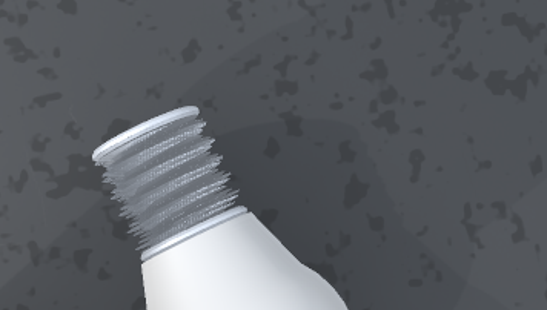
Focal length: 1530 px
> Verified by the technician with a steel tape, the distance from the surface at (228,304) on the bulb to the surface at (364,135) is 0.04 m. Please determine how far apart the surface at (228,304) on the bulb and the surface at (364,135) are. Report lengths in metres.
0.04 m
